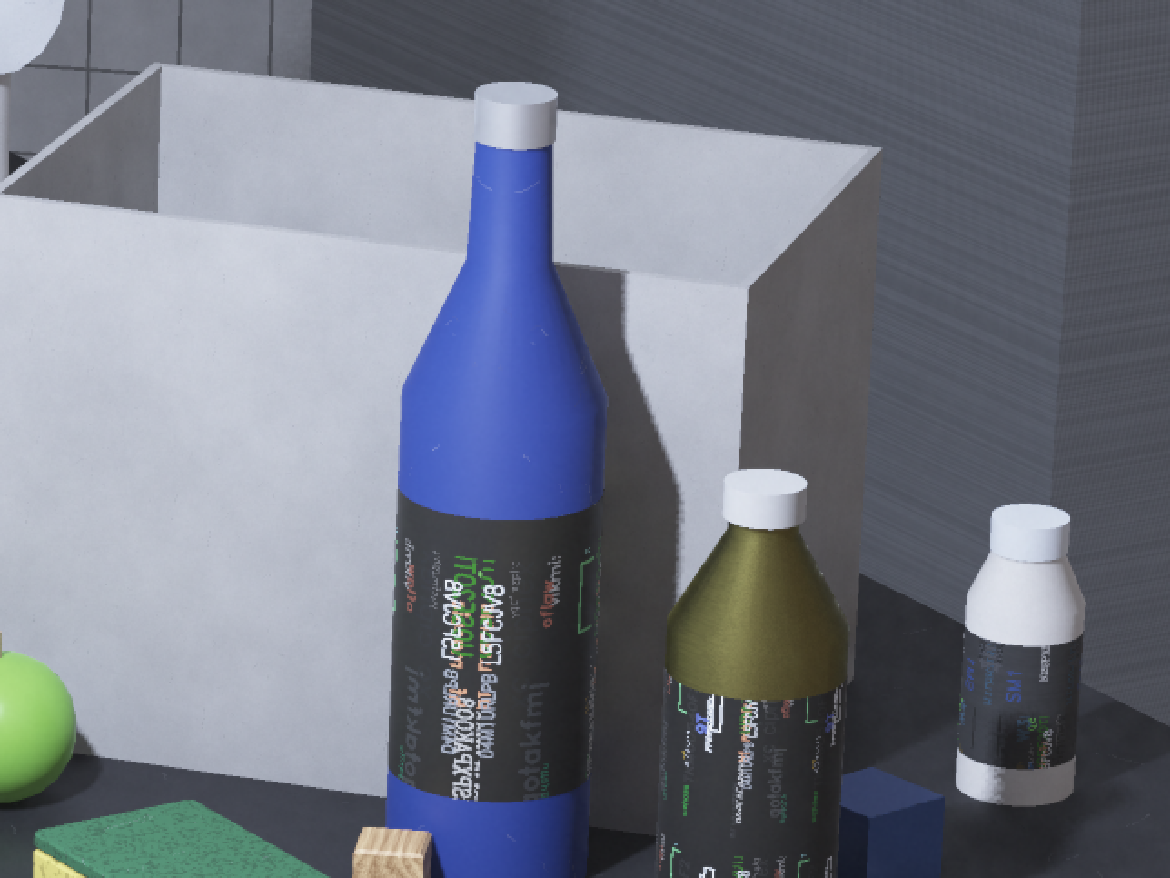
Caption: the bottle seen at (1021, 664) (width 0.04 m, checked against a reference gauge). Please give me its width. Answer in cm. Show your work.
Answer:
Physical size: about 4.0 cm (from the question)
Answer: 4.0 cm
